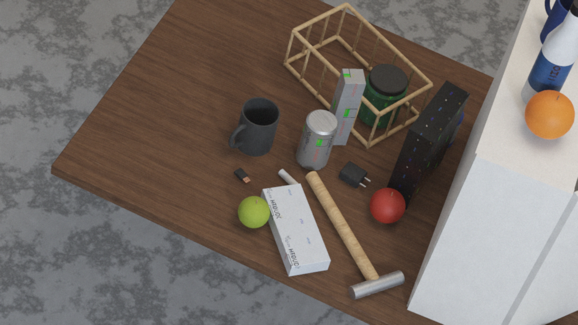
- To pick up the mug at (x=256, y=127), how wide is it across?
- 0.08 meters.
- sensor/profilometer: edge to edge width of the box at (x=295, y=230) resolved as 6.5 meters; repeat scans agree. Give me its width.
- That 6.5 meters doesn't fit this picture. I'd estimate 0.09 meters.
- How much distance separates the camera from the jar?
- 2.92 meters.
